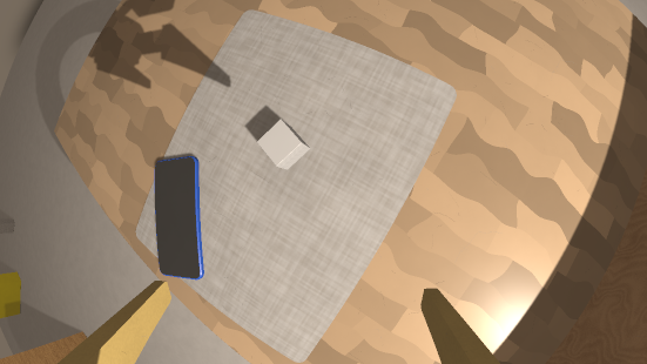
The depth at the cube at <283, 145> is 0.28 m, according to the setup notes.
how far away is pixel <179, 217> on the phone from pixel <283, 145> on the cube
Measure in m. 0.172 m
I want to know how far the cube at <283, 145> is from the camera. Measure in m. 0.28 m
